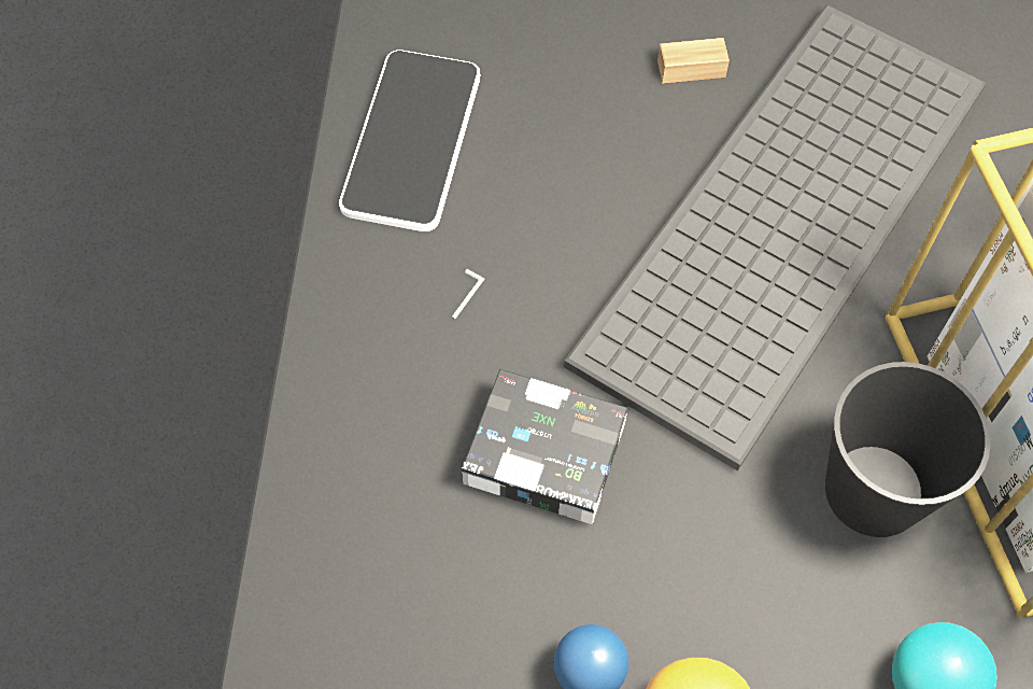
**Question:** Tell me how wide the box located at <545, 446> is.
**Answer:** 8.5 cm.

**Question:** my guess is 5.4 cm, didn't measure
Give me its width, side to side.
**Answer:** 8.5 cm.

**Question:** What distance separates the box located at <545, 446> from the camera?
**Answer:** 85.1 cm.

